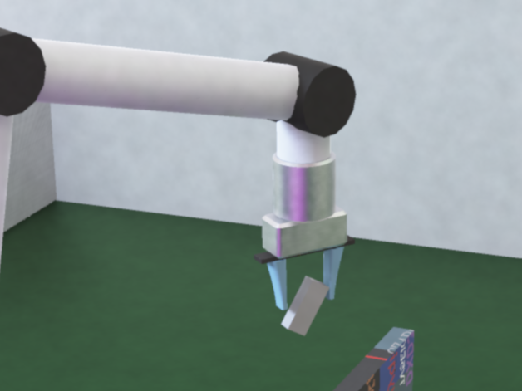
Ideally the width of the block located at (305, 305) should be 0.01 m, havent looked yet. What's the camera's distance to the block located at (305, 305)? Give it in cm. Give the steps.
True size ~ 3.2 cm
Edge pixels: (293, 299), (317, 312)
Apparent size = sqrt((317 - 293)**2 + (312 - 299)**2) = 27 px
Focal length ~ 1770 px
Distance = focal length * true size / apparent size = 1770 * 3.2 / 27 = 209.8 cm
